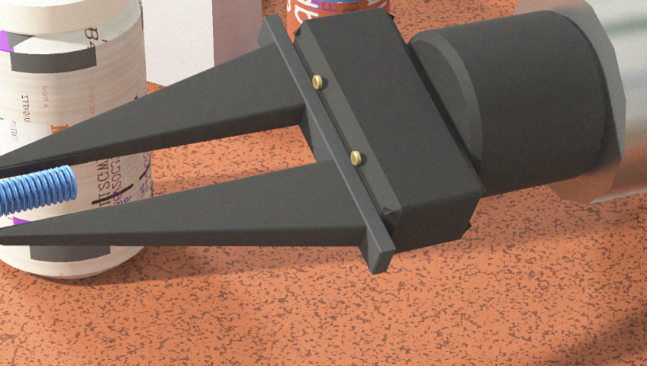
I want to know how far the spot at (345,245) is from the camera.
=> Estimated at 0.652 metres.
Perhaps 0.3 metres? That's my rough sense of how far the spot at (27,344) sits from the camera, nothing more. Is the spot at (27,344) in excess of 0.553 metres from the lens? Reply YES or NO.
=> YES.
